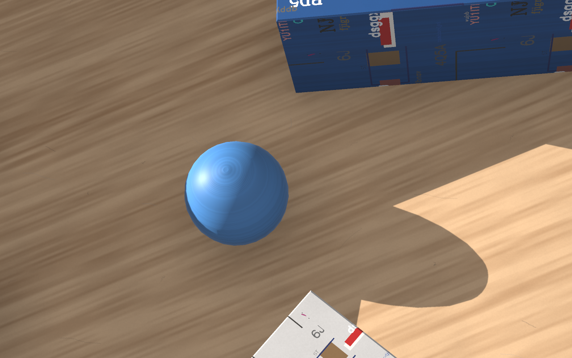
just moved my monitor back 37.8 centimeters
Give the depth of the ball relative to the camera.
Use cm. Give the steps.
Actual size ≈ 5.5 cm
Opposite edges: (184, 193), (288, 193)
Size in pixels = 288 - 184 = 104 px
Focal length ≈ 1010 px
Distance from the camera = focal length * actual size / size in pixels = 1010 * 5.5 / 104 = 53.4 cm
